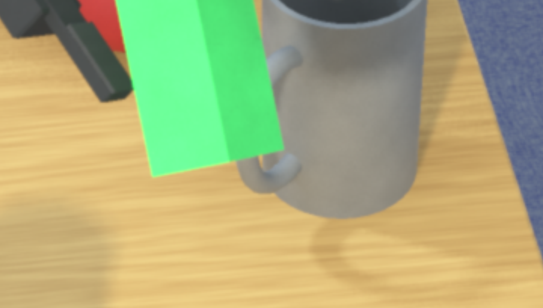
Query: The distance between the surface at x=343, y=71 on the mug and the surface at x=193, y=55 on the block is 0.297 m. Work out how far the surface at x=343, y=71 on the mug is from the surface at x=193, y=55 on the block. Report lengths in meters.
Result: 0.297 m, as you mentioned.
